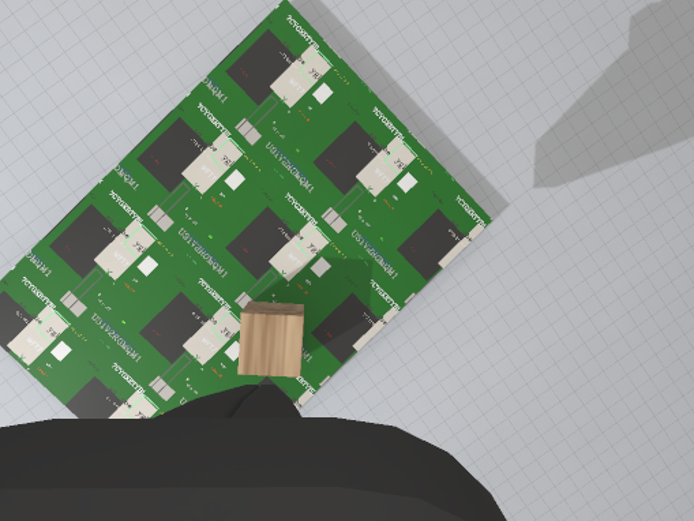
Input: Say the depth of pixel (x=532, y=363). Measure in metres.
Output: Along the camera's viewing axis, pixel (x=532, y=363) is 0.241 metres out.
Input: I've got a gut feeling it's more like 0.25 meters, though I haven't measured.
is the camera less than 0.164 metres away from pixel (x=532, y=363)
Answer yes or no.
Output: No
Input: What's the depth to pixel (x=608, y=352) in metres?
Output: The depth of pixel (x=608, y=352) is 0.244 metres.
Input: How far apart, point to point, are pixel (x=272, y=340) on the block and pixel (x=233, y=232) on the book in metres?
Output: Taking depth into account, pixel (x=272, y=340) on the block and pixel (x=233, y=232) on the book are 0.055 metres apart.
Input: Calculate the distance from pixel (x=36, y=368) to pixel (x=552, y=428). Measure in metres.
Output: From pixel (x=36, y=368) to pixel (x=552, y=428) it is 0.257 metres.
